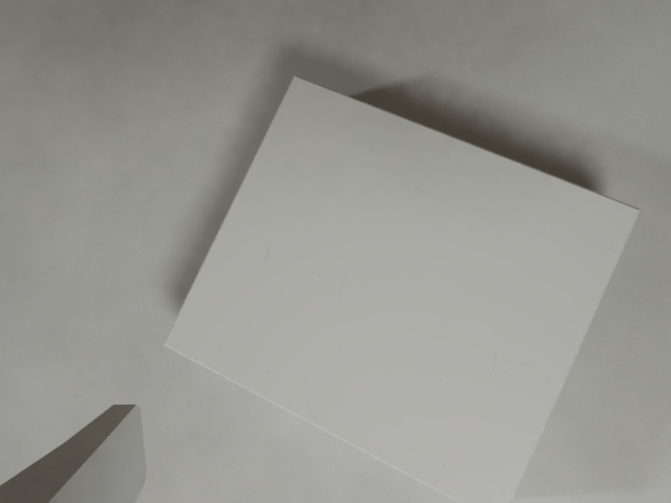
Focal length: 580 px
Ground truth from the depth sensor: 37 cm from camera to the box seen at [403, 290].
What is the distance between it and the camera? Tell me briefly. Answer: That's given as 37 cm.
